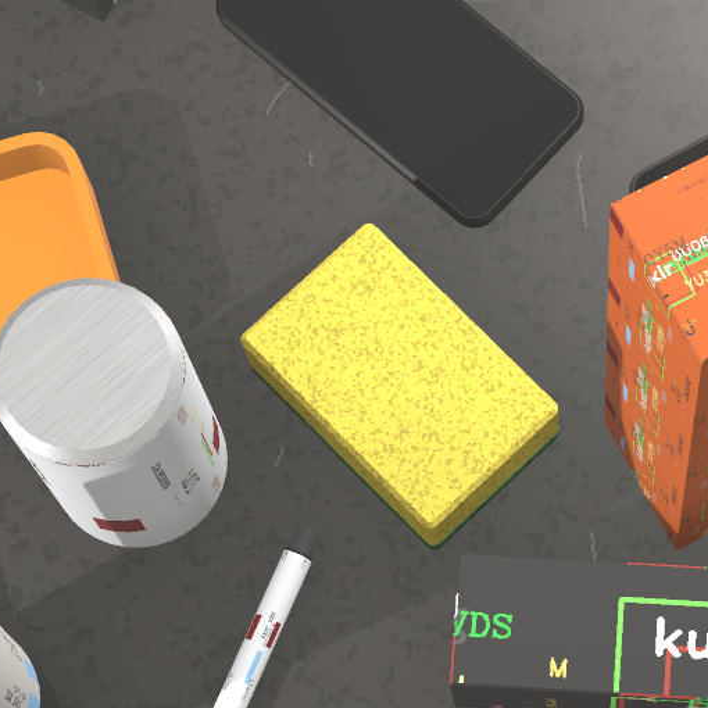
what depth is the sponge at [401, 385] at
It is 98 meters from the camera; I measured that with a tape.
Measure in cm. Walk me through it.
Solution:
98 meters can't be right, so I'll go by the picture.
Real span ≈ 10.7 cm
Edge pixels: (300, 283), (504, 487)
Span in pixels = √((504 − 300)² + (487 − 283)²) = 288 px
Focal length ≈ 2710 px
Depth = focal length × real span / span in pixels = 2710 × 10.7 / 288 = 100.7 cm
